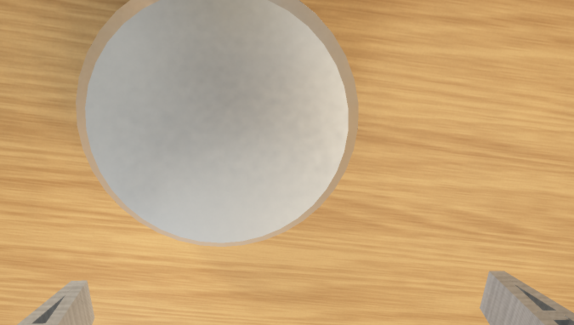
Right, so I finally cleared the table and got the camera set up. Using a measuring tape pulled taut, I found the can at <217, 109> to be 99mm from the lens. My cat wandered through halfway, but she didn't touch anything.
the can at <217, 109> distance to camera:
99mm
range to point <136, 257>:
143mm
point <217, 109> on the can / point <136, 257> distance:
72mm
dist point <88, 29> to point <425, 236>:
124mm
